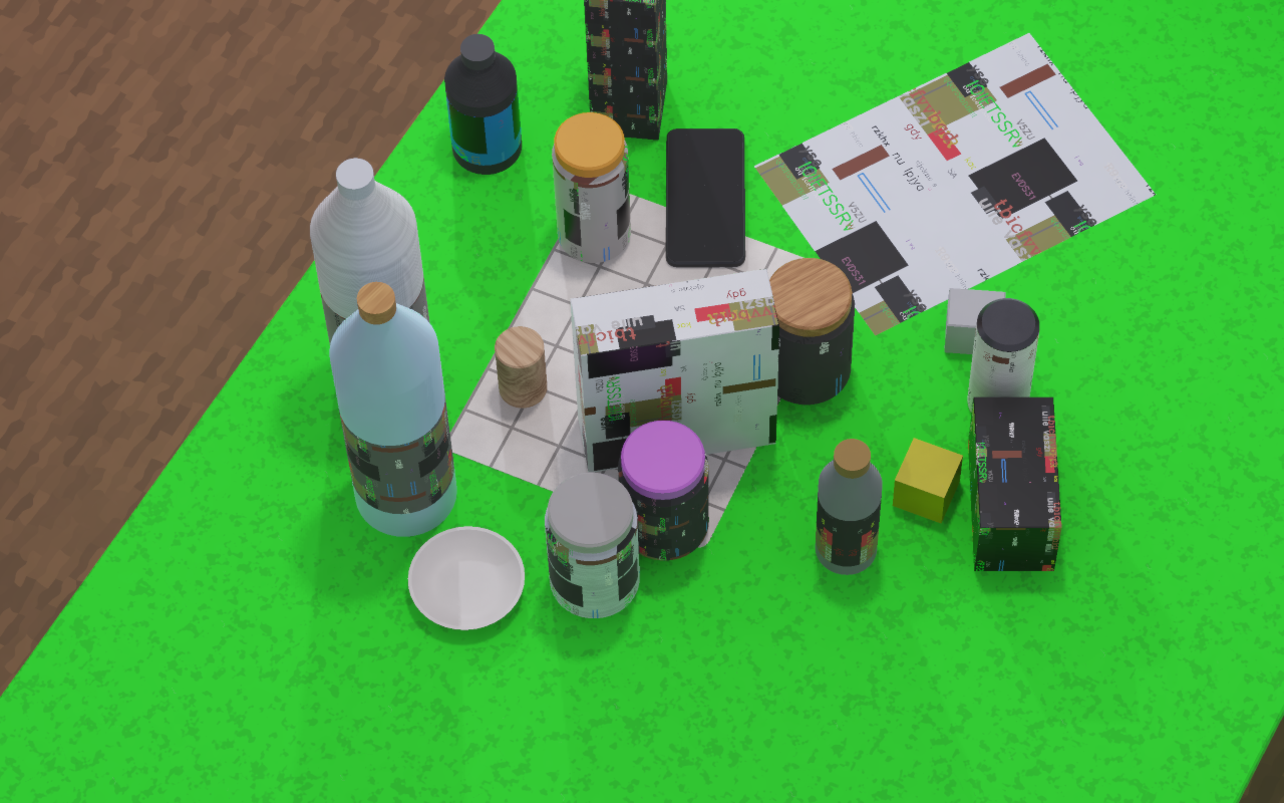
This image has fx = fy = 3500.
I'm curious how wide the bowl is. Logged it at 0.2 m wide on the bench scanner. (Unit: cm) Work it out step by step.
Real span = 20.0 cm (your figure)
So the width is 20.0 cm.
